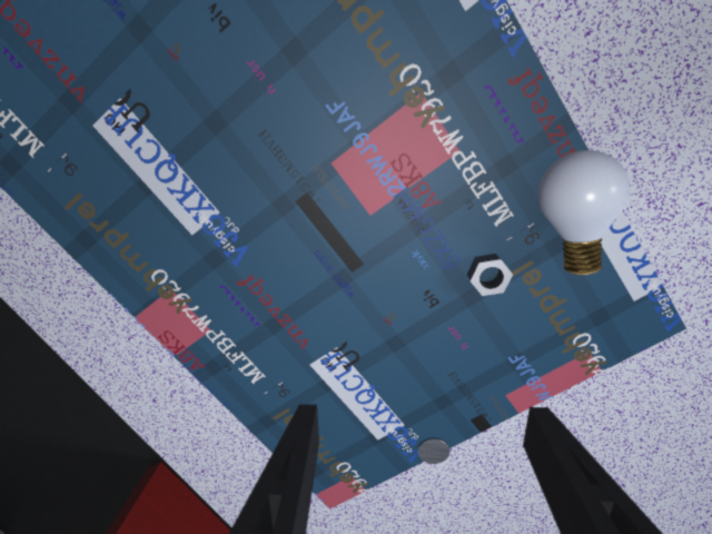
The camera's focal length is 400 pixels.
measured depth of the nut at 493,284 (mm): 220
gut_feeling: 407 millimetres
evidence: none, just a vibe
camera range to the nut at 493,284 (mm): 220
